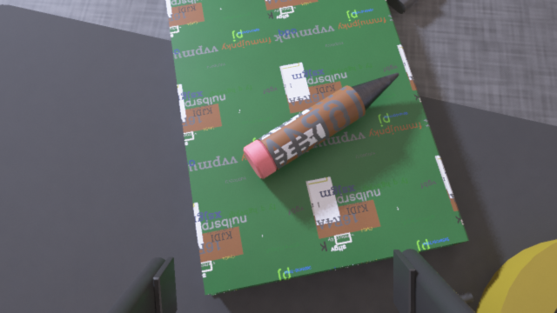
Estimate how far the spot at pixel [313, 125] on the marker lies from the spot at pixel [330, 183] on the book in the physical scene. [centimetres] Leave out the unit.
3.1
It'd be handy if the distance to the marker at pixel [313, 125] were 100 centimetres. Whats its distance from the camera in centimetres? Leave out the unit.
19.5
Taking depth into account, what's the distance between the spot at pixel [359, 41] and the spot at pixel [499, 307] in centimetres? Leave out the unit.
14.8
